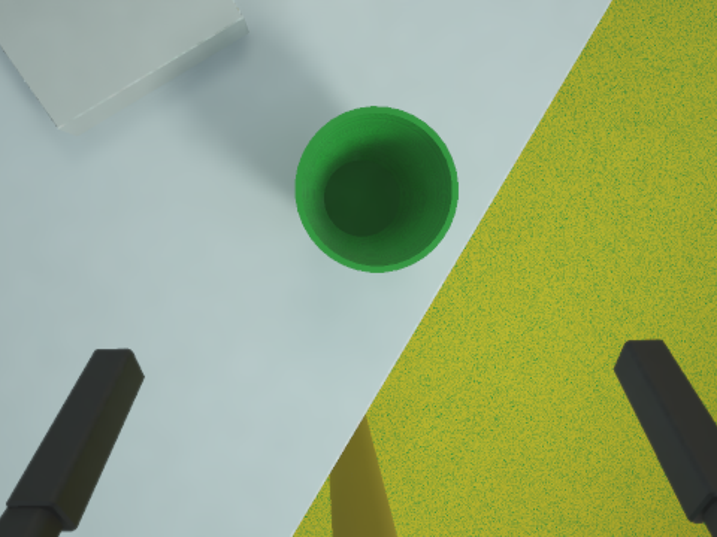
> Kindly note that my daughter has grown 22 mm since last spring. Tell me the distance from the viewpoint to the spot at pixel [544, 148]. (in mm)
approximately 1089 mm
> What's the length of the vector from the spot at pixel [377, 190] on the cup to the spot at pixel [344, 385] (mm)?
approximately 123 mm
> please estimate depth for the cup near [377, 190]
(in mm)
approximately 298 mm
